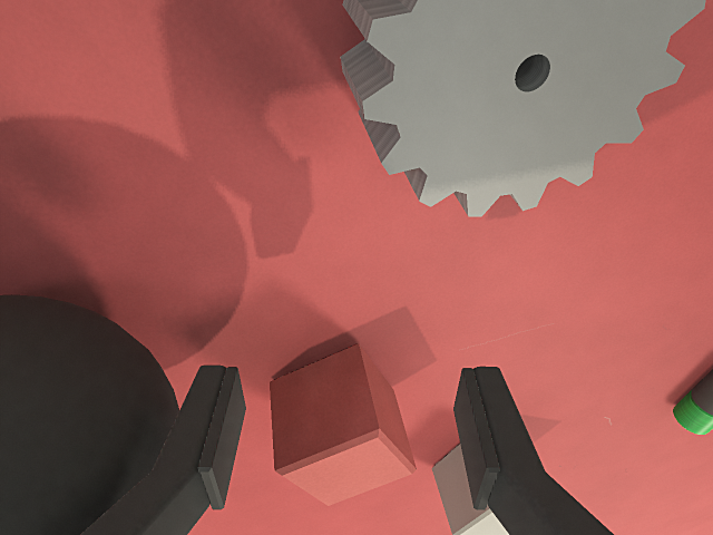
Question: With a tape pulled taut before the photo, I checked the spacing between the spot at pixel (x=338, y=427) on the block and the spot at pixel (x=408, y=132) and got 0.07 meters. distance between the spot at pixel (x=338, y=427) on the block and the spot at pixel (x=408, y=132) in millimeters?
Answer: 70

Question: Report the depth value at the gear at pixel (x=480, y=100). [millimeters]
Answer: 62

